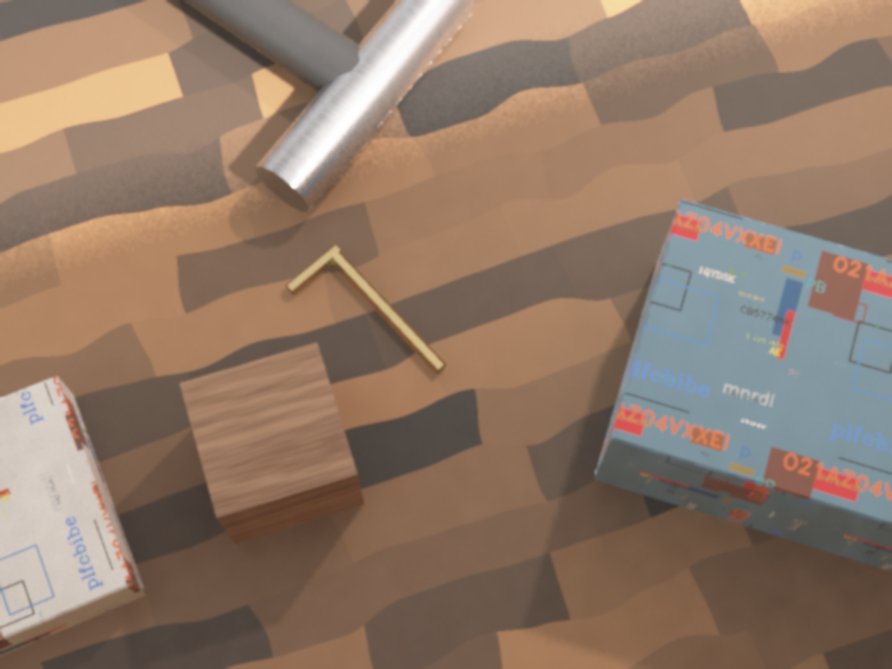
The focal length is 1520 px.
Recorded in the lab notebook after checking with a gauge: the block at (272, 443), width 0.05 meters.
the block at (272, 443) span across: 0.05 meters
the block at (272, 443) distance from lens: 0.529 meters
